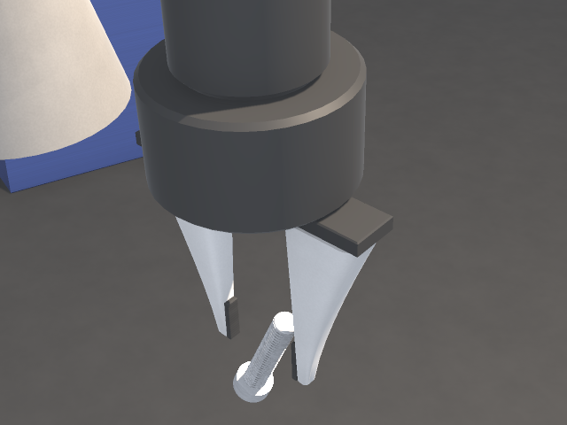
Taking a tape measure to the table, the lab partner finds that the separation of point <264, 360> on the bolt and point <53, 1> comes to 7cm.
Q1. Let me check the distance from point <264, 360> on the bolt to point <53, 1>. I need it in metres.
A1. 0.07m

